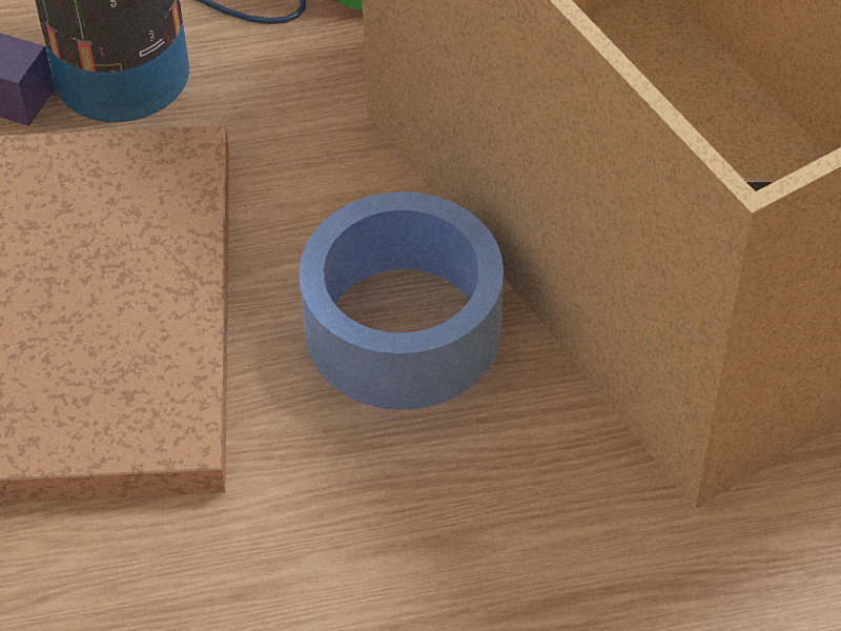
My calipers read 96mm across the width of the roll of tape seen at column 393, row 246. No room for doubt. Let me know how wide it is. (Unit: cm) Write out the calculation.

Physical span = 9.6 cm (from the question)
Answer: 9.6 cm
